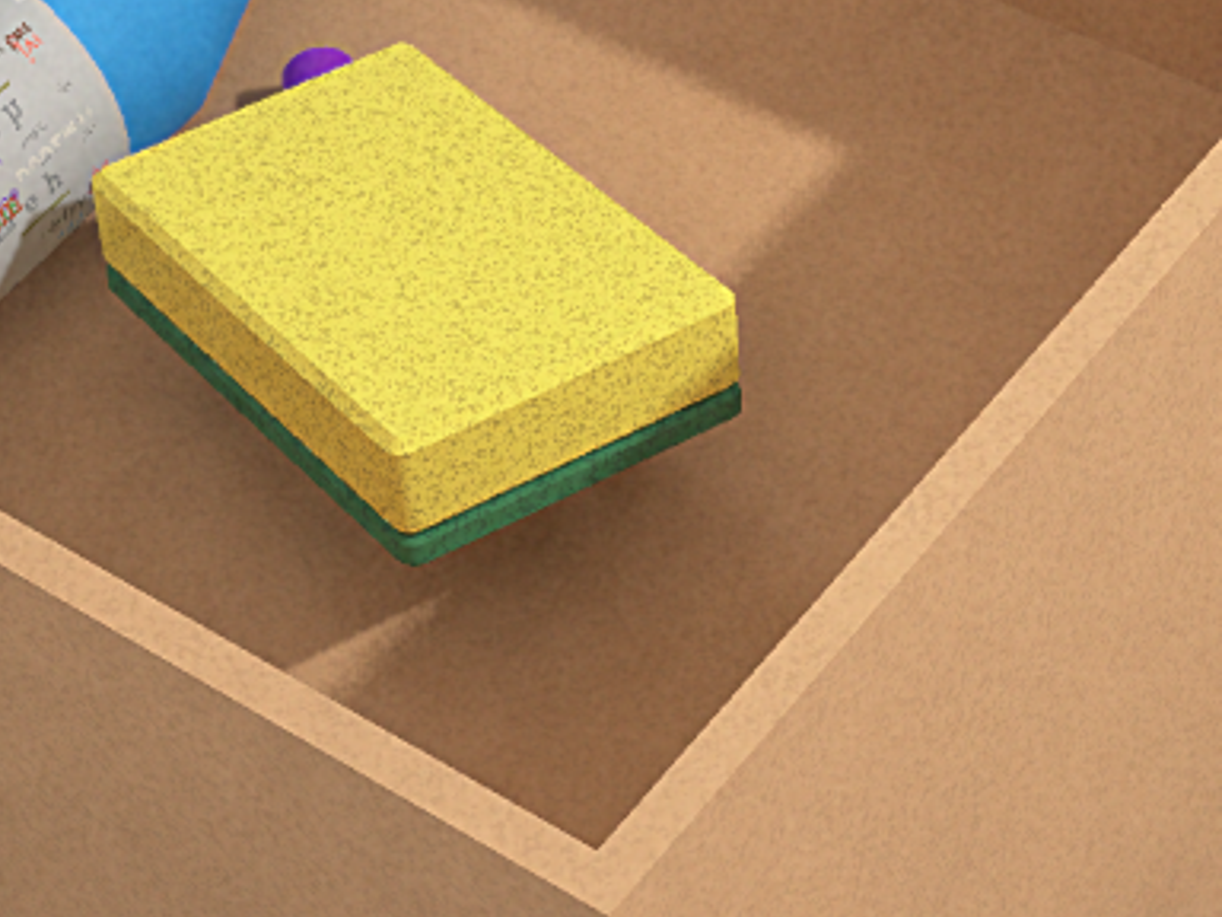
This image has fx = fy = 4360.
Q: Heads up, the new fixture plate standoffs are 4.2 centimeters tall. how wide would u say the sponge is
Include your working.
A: Distance ≈ 74.5 cm
Edges: (275, 445), (549, 152)
Apparent span = √((549 - 275)² + (445 - 152)²) = 401 px
Real span = distance × apparent span / focal length = 74.5 × 401 / 4360 = 6.9 cm
